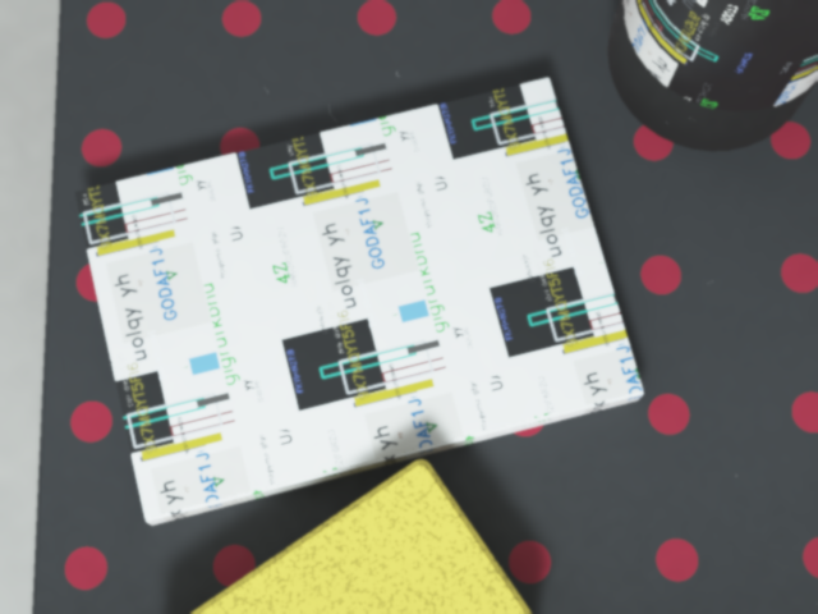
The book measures 12 cm across.
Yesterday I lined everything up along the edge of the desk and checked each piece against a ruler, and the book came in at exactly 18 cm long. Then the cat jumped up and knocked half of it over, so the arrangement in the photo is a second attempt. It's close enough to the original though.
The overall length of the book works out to 18 cm.
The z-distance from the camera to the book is 53.5 cm.
